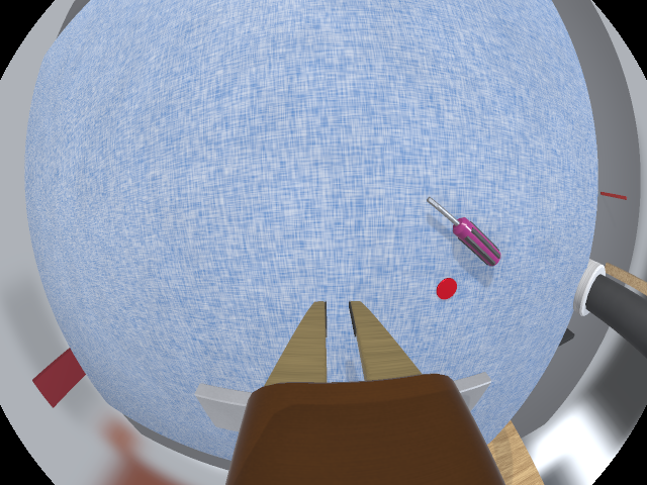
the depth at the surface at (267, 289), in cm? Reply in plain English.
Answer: Measured from the camera, the surface at (267, 289) is 19.4 centimeters away.
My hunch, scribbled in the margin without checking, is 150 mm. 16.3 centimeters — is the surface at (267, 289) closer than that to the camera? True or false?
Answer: false
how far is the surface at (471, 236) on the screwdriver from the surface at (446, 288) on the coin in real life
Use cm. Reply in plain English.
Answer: A string stretched from the surface at (446, 288) on the coin to the surface at (471, 236) on the screwdriver would measure 5.5 centimeters.
